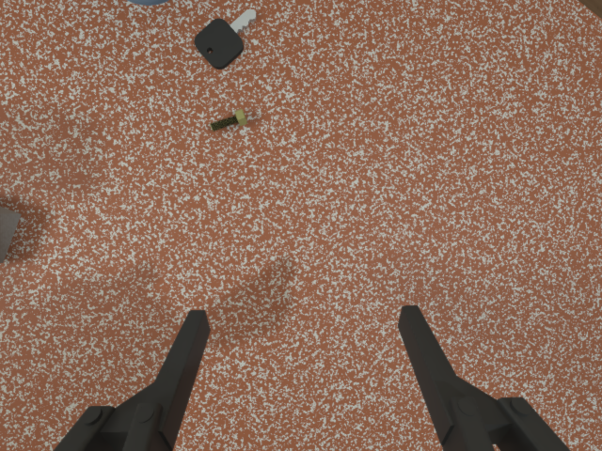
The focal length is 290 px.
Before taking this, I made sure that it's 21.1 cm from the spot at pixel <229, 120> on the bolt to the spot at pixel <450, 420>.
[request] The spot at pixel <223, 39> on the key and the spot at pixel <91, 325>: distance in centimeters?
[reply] ~23.9 cm
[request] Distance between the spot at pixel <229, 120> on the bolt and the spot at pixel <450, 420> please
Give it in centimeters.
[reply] 21.1 cm
